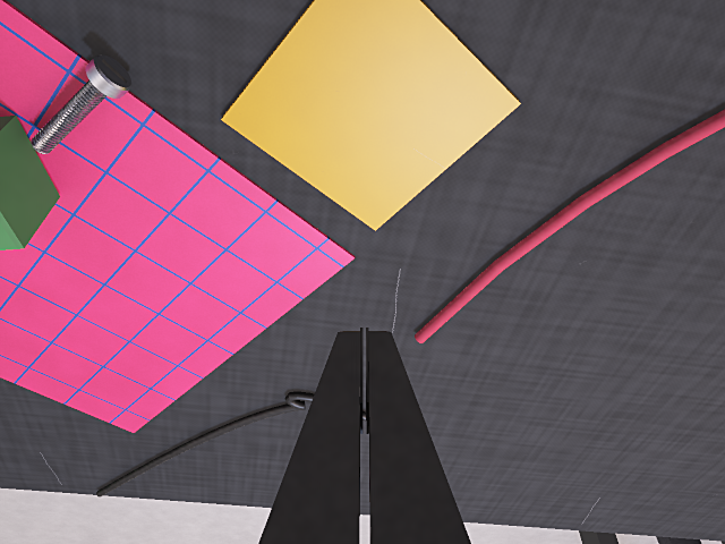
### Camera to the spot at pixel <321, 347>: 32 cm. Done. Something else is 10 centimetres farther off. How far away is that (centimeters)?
42

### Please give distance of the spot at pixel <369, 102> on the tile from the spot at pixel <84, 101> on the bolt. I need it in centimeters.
10.7

